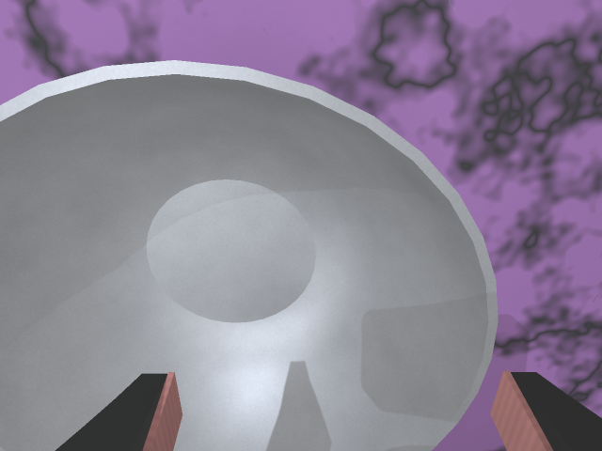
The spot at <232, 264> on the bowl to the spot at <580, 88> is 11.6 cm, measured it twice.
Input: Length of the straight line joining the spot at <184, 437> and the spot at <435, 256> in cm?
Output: 10.3 cm
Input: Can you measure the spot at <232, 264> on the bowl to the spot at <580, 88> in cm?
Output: 11.6 cm
